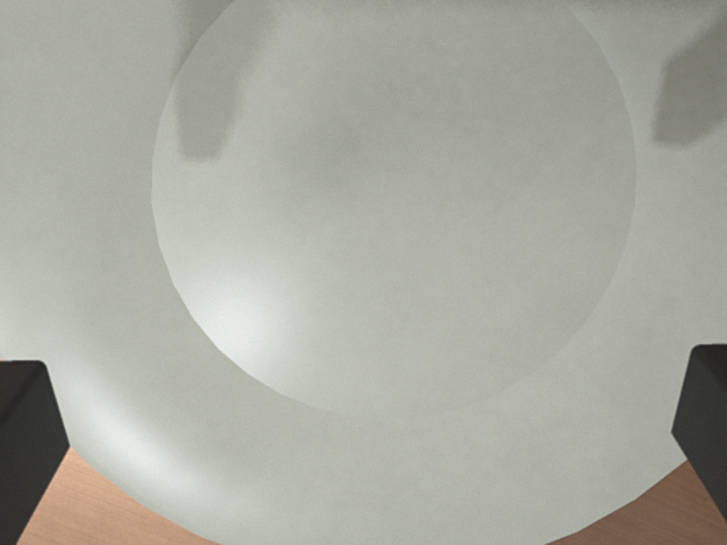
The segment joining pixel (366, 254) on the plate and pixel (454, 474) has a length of 77 millimeters.
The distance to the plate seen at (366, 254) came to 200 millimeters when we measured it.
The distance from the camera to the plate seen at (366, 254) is 200 millimeters.
